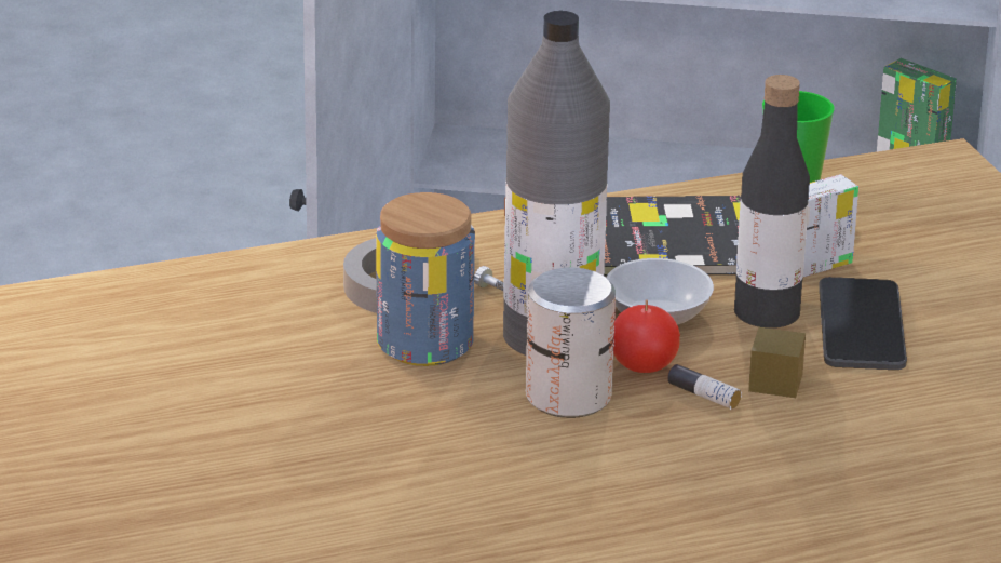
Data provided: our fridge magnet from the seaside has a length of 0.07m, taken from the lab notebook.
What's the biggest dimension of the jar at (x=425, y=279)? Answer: The span of the jar at (x=425, y=279) along its longest direction is 0.15m.
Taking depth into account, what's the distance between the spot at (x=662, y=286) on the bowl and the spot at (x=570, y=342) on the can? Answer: Straight-line distance, the spot at (x=662, y=286) on the bowl to the spot at (x=570, y=342) on the can: 0.24m.
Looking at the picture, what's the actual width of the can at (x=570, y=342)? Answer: The width of the can at (x=570, y=342) is 0.07m.
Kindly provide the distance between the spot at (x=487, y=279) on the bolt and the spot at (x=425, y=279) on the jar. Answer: Taking depth into account, the spot at (x=487, y=279) on the bolt and the spot at (x=425, y=279) on the jar are 0.17m apart.
